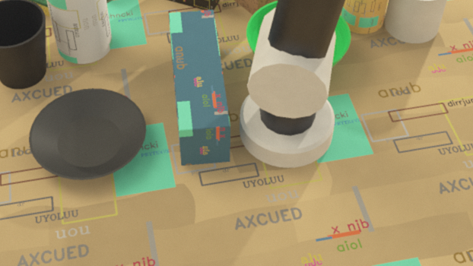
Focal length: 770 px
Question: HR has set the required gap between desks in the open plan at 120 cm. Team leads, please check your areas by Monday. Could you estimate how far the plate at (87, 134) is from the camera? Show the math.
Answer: Real size ≈ 14.0 cm
Endpoints: (29, 134), (145, 134)
Apparent size = 145 - 29 = 116 px
Distance from the camera = focal length × real size / apparent size = 770 × 14.0 / 116 = 92.9 cm
